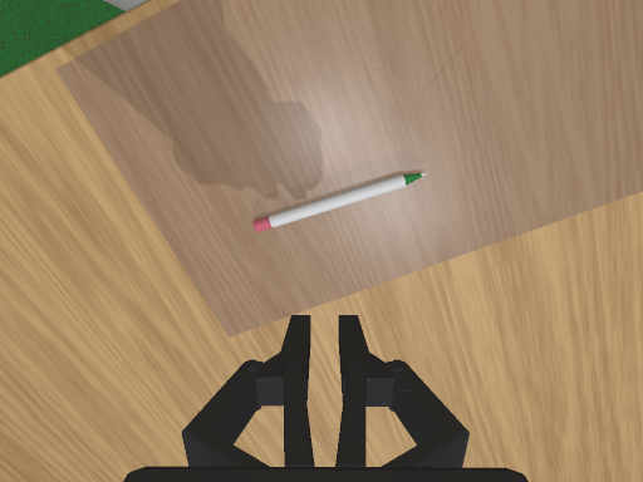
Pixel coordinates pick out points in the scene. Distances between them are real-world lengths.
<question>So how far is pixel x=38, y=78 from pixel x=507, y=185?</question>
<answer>Around 0.361 m</answer>
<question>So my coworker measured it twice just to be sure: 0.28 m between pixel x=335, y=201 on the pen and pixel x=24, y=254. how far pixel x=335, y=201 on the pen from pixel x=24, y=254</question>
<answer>0.28 m</answer>
